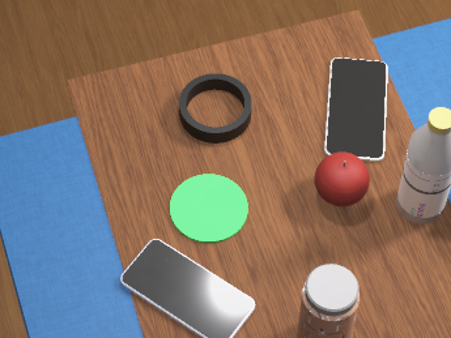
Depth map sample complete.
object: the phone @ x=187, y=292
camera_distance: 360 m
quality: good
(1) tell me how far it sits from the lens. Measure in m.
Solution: It looks closer to 1.64 m, so I'd double-check that 360 m.
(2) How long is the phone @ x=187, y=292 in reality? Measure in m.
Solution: 0.15 m
